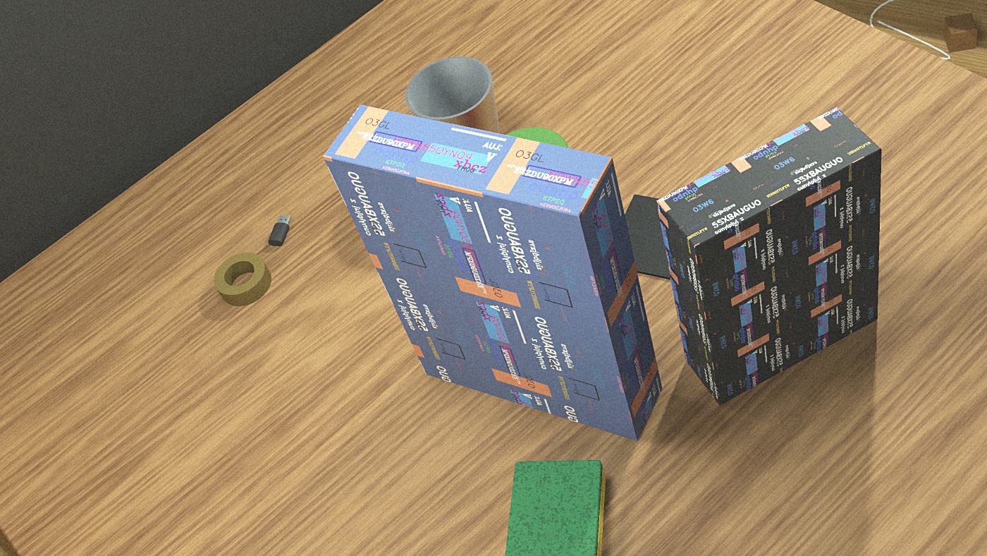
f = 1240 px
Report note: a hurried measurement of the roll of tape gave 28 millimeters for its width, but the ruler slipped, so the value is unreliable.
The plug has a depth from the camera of 1287 millimeters.
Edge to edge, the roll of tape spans 53 millimeters.
